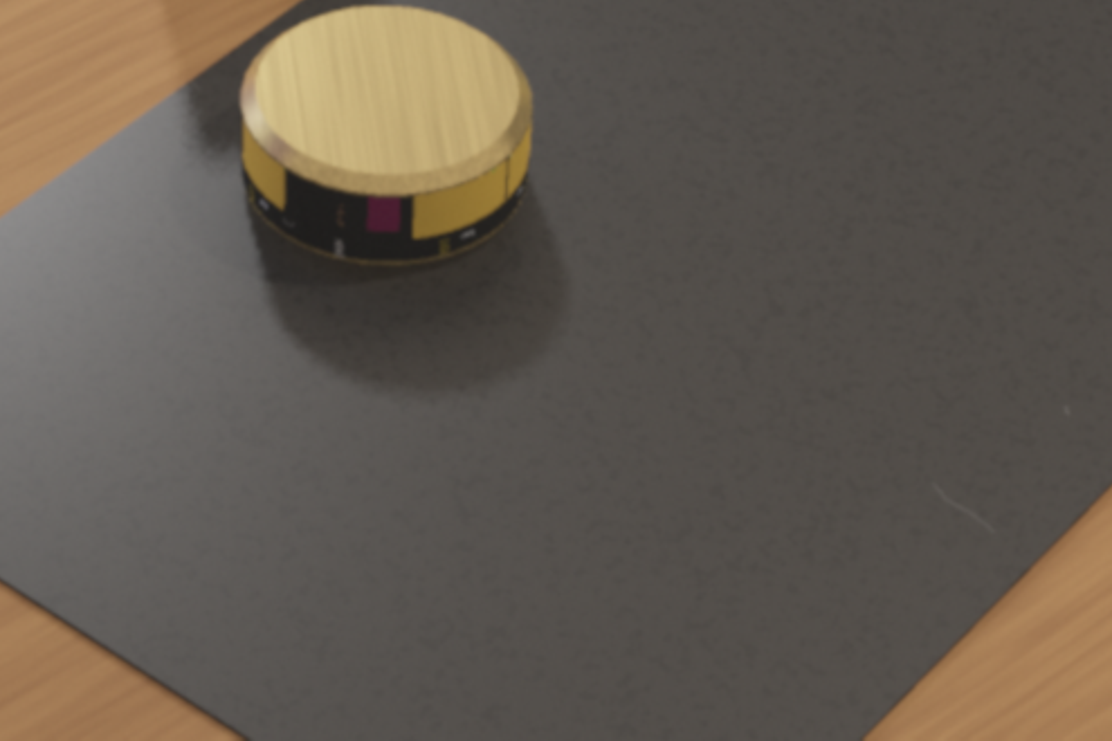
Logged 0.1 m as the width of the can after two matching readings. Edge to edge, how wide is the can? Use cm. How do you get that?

Real size ~ 10.0 cm (your figure)
So the width is 10.0 cm.
